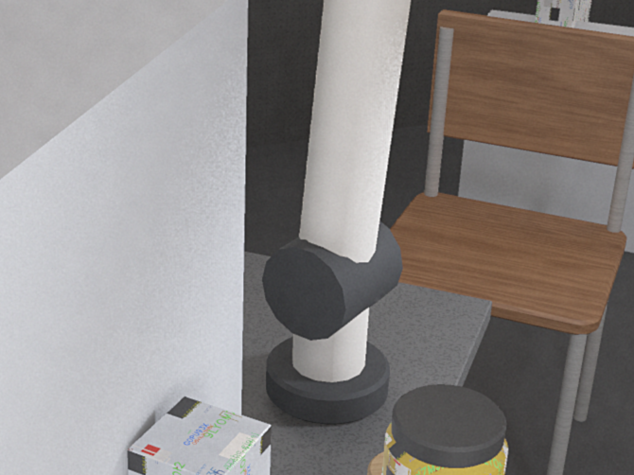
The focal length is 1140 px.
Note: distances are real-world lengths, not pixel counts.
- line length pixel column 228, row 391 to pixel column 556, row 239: 137.2 centimeters
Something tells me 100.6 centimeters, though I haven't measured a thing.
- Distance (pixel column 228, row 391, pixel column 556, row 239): 137.2 centimeters
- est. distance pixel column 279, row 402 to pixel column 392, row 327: 21.1 centimeters
